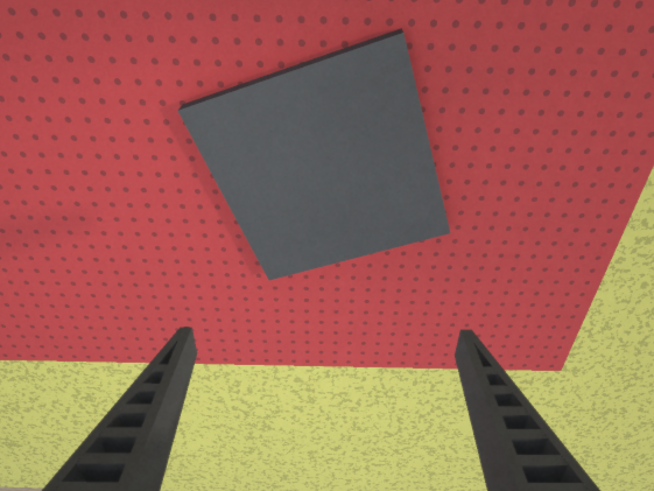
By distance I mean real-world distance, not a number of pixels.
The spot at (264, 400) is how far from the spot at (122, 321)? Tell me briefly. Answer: Roughly 11.1 centimeters.
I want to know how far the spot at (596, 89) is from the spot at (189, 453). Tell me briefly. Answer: roughly 36.6 centimeters
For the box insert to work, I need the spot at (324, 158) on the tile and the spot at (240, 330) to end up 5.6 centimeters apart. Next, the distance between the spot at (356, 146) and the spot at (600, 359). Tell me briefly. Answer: About 22.3 centimeters, straight-line.
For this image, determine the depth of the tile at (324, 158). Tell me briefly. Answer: 21.8 centimeters or so.
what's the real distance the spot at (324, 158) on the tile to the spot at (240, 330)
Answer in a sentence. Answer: I get 13.1 centimeters.
